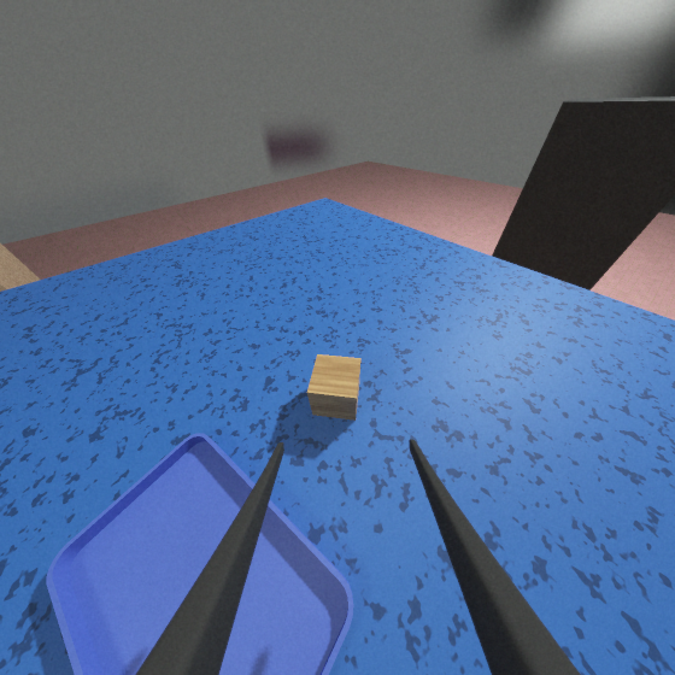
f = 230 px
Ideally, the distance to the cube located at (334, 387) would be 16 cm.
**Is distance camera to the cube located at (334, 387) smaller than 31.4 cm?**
Yes

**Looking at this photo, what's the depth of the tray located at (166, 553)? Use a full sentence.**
Relative to the camera, the tray located at (166, 553) sits at a depth of 15.7 cm.

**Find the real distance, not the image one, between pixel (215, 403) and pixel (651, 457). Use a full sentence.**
Between pixel (215, 403) and pixel (651, 457), the distance is 38.2 cm.

